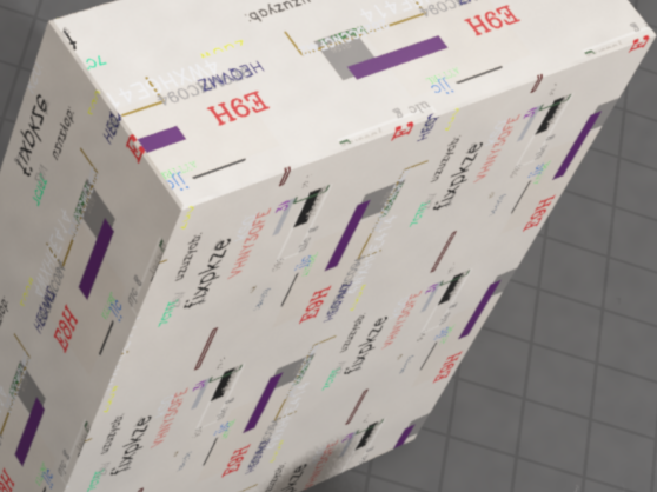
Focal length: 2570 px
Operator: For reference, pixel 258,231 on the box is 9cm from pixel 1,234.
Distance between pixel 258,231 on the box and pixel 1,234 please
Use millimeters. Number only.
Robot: 90
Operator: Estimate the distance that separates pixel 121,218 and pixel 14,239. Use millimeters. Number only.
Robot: 65
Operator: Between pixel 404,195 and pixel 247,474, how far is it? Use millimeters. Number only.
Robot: 153
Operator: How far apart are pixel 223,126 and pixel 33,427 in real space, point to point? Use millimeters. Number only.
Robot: 140
